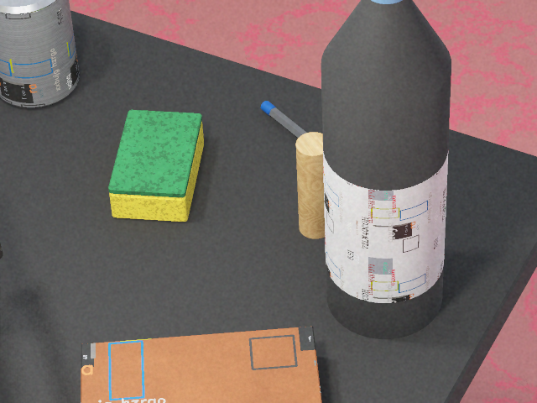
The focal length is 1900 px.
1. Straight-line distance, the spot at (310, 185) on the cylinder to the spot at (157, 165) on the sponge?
approximately 0.13 m
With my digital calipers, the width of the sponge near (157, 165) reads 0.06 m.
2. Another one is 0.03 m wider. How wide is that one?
0.09 m
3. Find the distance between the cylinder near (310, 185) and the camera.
approximately 1.34 m
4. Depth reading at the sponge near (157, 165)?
approximately 1.39 m
